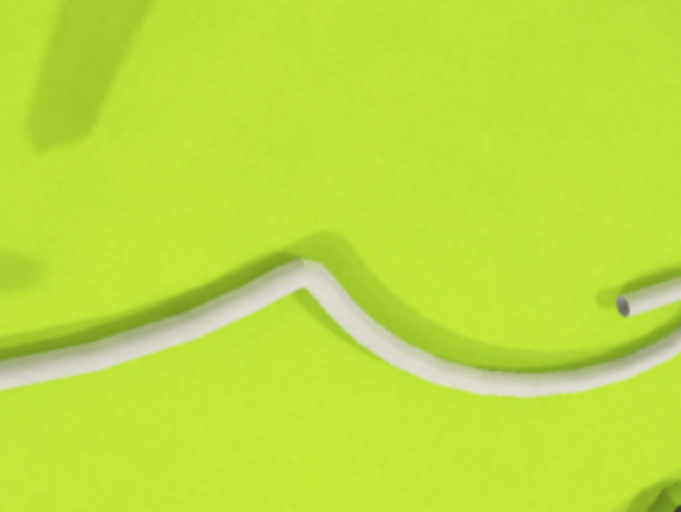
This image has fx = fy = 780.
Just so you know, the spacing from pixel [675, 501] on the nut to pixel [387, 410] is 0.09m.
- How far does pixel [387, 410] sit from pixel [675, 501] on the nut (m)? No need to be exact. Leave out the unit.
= 0.09
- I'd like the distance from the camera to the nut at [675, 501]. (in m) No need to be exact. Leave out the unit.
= 0.18
